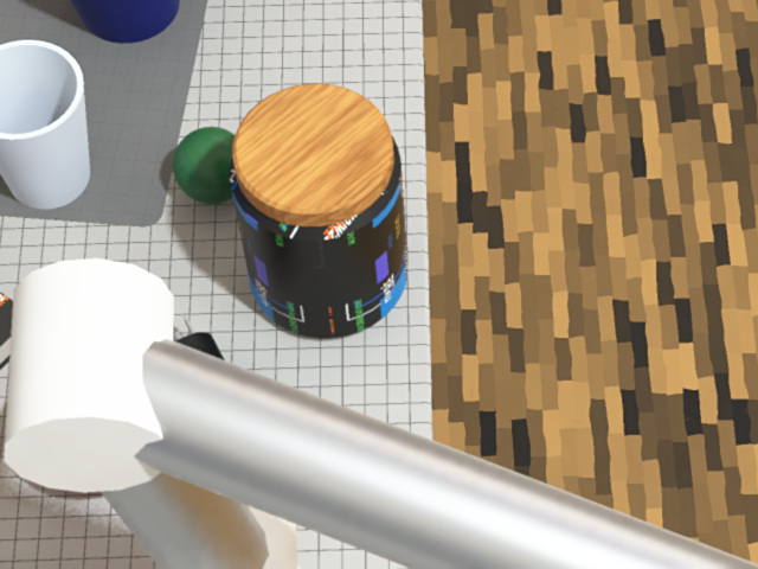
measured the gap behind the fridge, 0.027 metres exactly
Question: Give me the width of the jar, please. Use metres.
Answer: Around 0.08 metres

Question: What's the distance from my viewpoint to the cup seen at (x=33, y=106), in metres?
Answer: Around 1.14 metres

